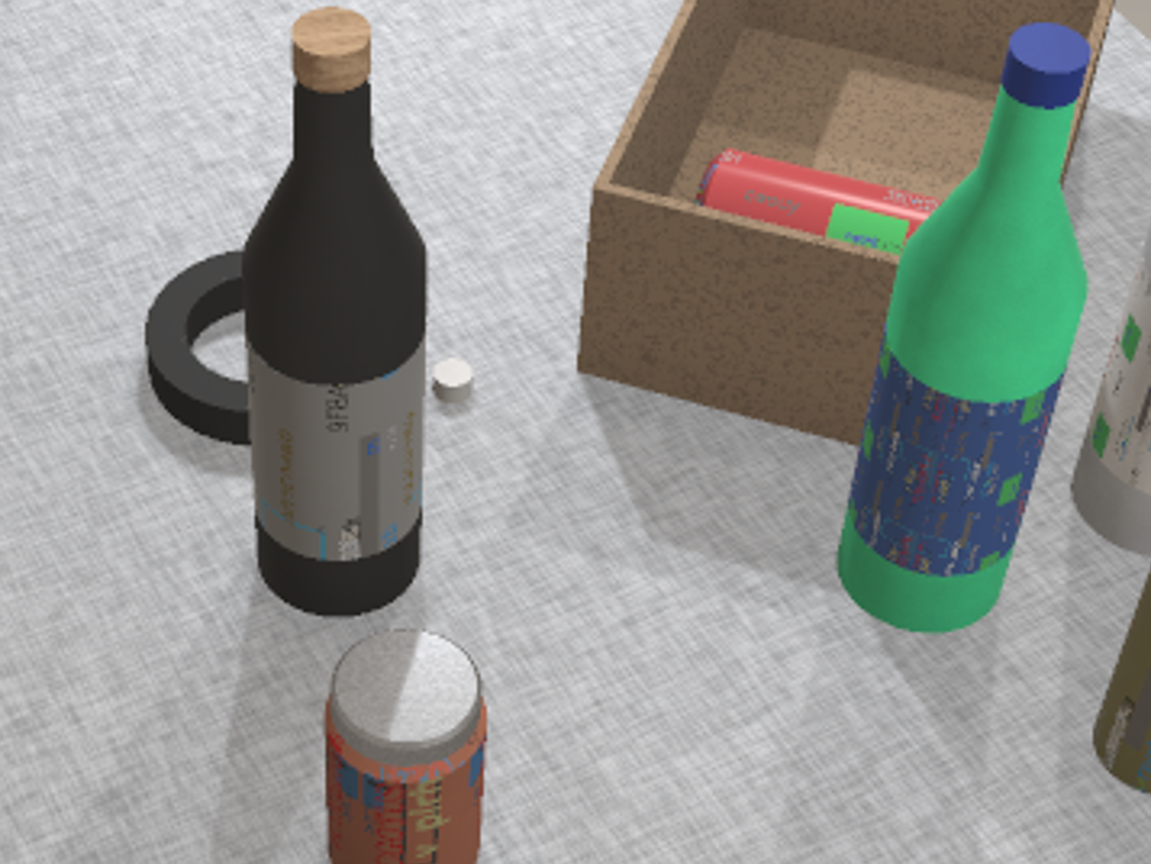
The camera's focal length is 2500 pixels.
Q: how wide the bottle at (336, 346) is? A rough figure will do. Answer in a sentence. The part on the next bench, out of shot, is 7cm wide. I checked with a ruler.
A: My estimate is 7cm.
